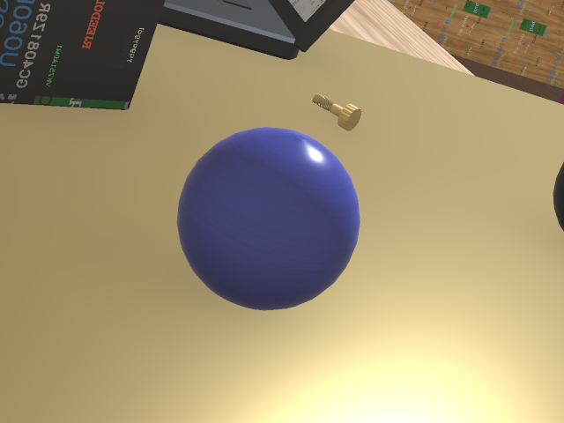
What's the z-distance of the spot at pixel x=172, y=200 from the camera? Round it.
48 centimetres
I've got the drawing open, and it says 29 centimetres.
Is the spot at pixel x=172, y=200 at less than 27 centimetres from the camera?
Nope
